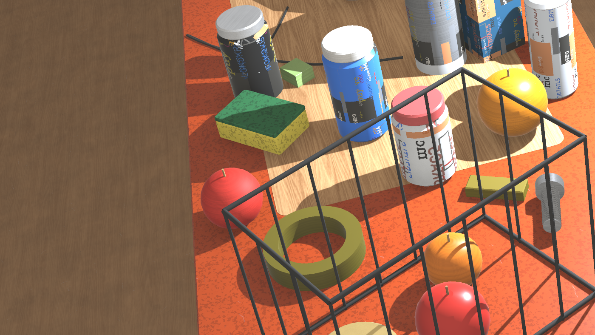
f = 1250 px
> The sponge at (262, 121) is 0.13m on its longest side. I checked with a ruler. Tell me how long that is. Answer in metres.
0.13m
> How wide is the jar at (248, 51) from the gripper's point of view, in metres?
Around 0.08m
